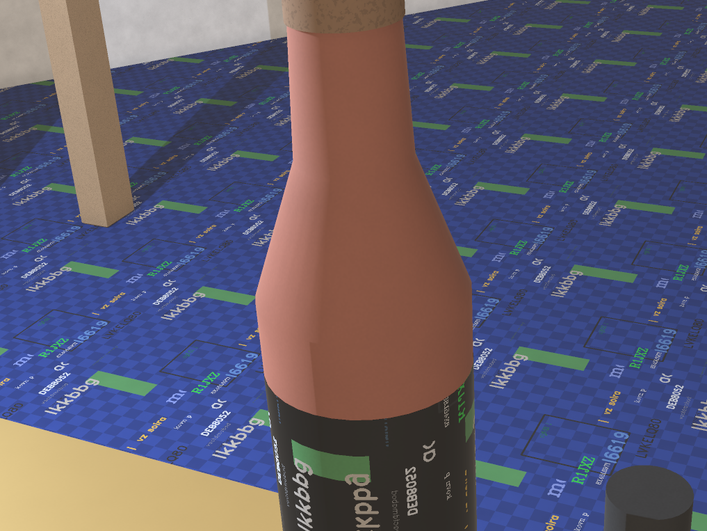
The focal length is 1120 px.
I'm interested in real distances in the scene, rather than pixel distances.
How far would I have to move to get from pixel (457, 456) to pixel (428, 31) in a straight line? 337.3 cm
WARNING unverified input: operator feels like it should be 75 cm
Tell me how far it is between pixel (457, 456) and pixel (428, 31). 337.3 cm
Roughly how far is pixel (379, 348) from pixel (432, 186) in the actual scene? 220.7 cm
